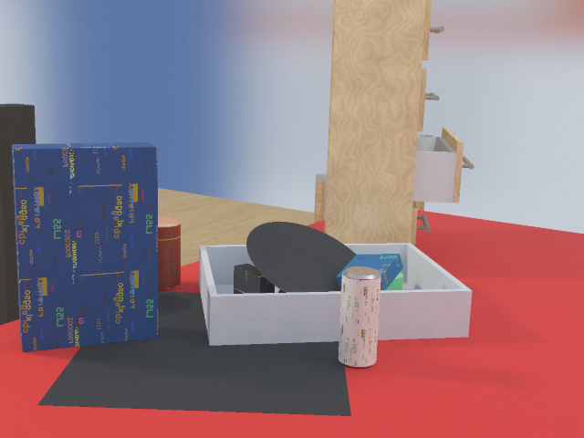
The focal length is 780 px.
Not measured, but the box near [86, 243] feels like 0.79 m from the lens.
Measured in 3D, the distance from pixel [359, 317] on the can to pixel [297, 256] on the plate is 0.279 m.
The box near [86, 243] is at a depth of 1.091 m.
